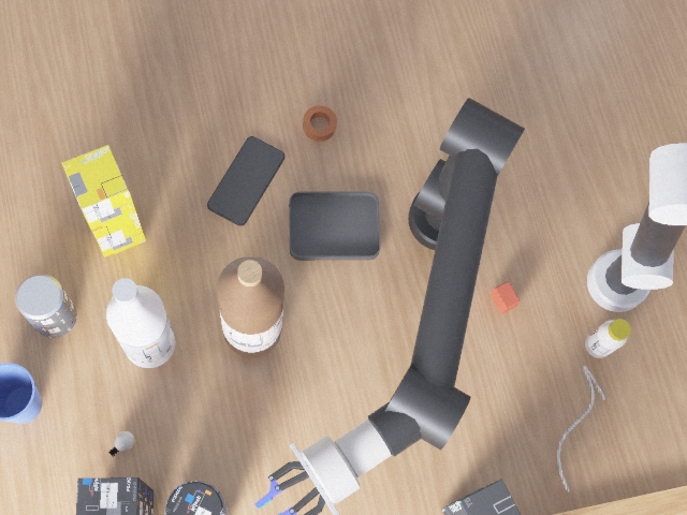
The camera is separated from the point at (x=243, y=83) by 1.7 metres.
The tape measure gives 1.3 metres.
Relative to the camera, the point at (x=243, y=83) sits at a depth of 1.3 metres.
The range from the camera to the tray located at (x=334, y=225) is 1.3 metres.
